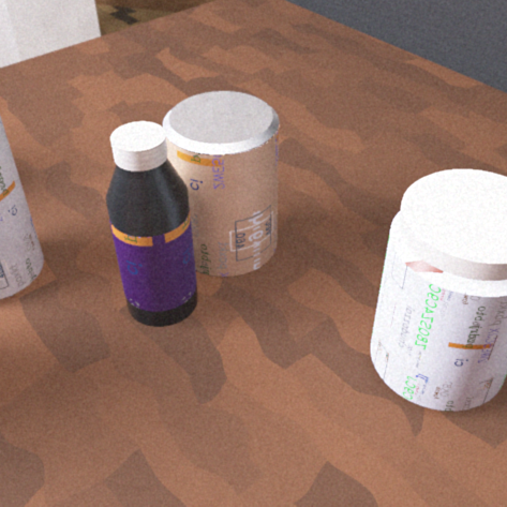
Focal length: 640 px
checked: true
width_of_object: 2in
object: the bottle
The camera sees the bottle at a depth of 16in.
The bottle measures 2in across.
